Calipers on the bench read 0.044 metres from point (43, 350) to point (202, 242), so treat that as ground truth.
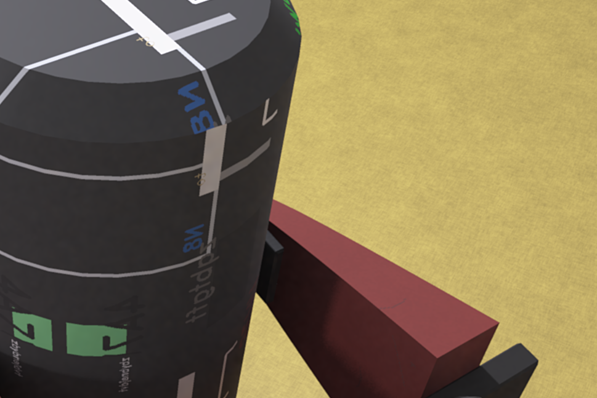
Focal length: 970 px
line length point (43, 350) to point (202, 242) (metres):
0.044
